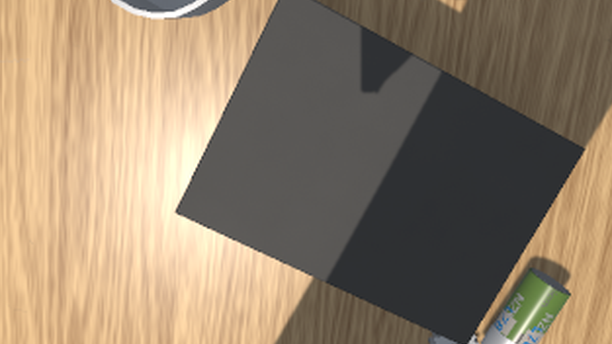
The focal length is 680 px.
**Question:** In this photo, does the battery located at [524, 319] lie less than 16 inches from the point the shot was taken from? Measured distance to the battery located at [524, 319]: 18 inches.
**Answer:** No

